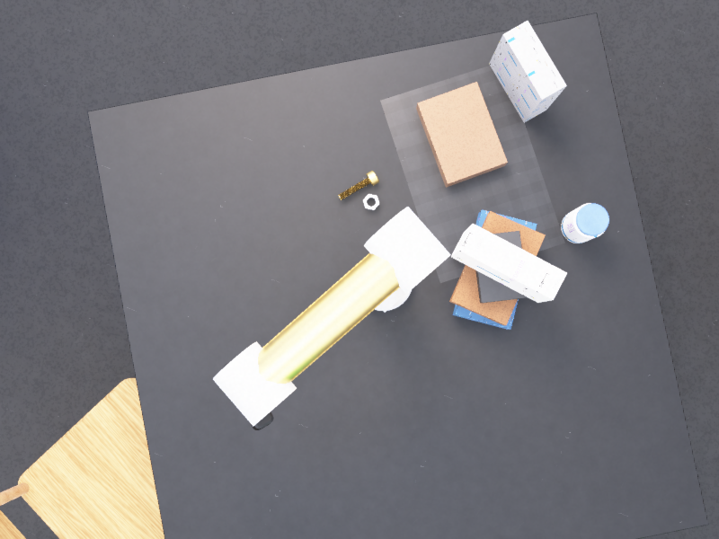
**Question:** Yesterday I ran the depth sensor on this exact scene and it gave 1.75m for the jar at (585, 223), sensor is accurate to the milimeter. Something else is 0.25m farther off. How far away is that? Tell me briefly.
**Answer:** Going by the figure you gave, it's 2m.

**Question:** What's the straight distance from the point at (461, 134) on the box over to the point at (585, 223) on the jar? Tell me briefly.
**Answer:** 0.29m

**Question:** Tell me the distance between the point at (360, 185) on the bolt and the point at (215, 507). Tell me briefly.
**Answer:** I get 0.67m.

